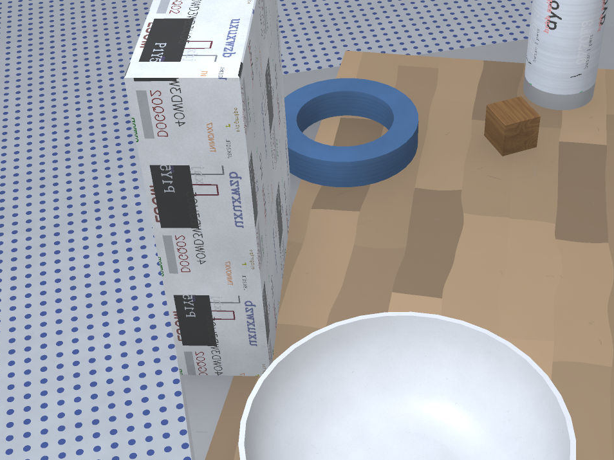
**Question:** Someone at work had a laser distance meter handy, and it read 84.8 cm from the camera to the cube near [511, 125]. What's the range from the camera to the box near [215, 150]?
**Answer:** The camera depth at the box near [215, 150] is 56.9 cm.

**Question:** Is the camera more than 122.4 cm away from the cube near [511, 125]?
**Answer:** No

